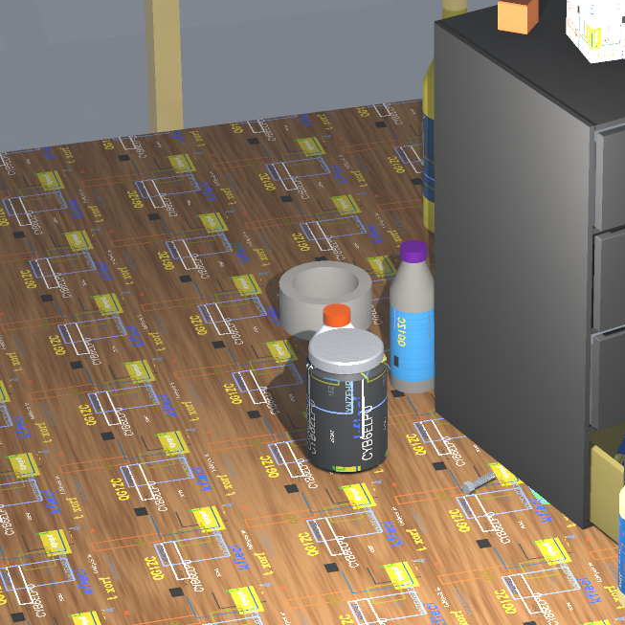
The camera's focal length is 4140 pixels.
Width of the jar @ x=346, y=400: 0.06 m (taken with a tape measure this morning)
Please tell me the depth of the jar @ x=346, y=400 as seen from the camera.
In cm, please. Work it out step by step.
True size = 6.0 cm (given)
Endpoints: (306, 401), (387, 401)
Size in the image = 387 - 306 = 81 px
Distance from the camera = focal length × true size / size in the image = 4140 × 6.0 / 81 = 306.7 cm
